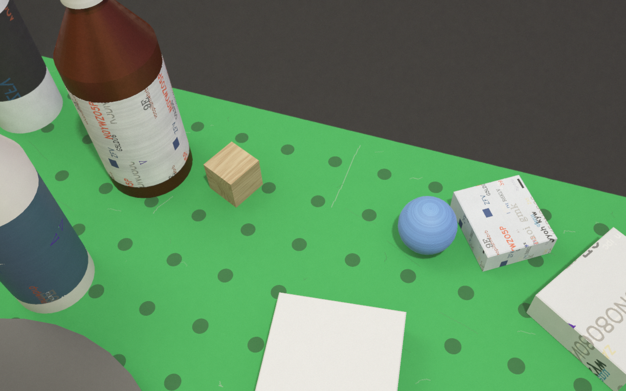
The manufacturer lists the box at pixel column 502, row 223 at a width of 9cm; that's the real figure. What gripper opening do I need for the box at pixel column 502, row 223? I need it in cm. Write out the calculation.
Real size ≈ 9.0 cm (given)
No estimate is needed, so the answer is 9.0 cm.
